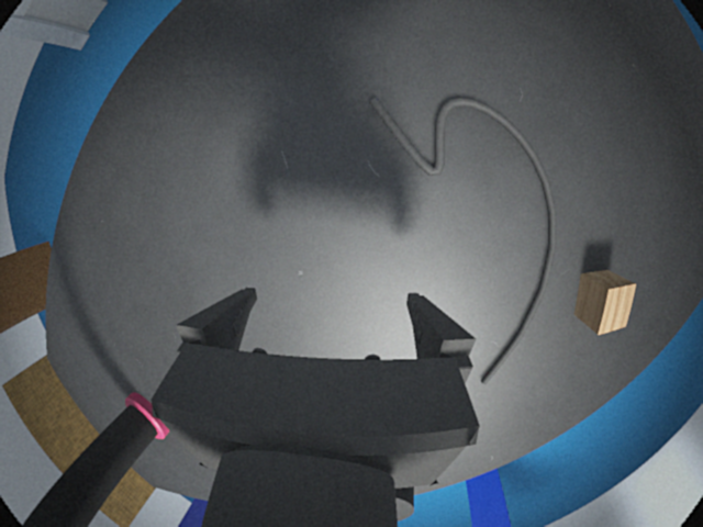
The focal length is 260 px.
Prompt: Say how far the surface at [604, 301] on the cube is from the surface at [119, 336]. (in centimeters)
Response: 51.6 centimetres.

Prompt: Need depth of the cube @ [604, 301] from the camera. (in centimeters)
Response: 12.1 centimetres.

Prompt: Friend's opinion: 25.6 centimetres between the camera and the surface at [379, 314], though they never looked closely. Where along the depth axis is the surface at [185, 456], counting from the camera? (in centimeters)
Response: 31.9 centimetres.

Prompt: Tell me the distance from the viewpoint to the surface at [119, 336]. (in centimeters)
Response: 24.8 centimetres.

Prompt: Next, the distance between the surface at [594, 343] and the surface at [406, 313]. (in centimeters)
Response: 19.5 centimetres.

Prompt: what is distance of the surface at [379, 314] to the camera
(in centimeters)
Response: 18.2 centimetres.

